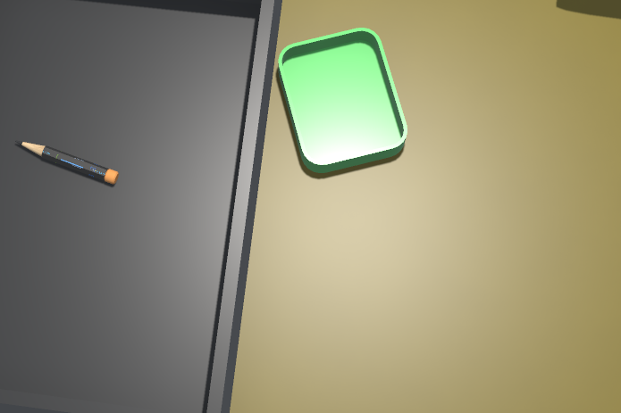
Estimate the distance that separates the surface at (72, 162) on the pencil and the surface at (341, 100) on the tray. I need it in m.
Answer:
0.228 meters
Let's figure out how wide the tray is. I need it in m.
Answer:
0.09 meters
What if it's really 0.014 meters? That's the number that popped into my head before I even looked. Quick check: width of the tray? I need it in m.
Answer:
0.09 meters
